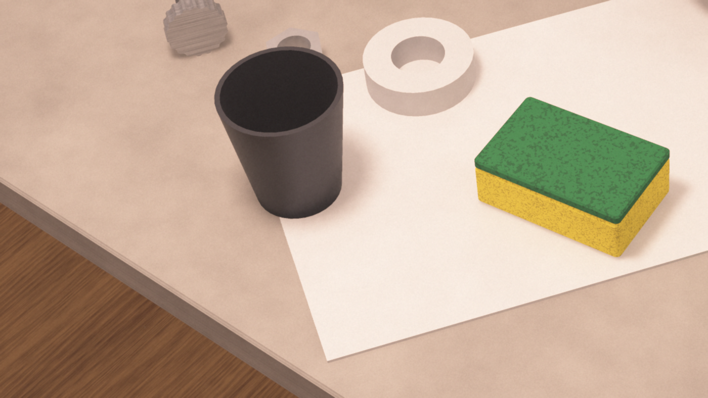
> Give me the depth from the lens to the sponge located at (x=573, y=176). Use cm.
90.6 cm
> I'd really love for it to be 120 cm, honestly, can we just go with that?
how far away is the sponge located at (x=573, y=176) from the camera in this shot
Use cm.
90.6 cm
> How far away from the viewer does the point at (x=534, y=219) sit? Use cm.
92.6 cm
